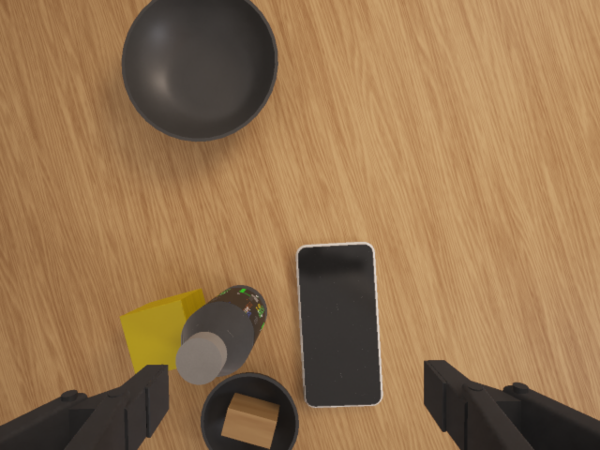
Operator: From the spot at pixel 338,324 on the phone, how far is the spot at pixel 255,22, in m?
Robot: 0.294m.
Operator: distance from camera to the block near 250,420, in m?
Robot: 0.31m.
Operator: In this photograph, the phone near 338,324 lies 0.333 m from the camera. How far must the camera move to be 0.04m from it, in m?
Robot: 0.293m.
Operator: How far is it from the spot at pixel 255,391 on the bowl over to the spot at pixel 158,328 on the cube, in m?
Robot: 0.118m.
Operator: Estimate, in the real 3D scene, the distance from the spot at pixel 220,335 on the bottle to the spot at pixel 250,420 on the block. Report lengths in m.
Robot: 0.125m.
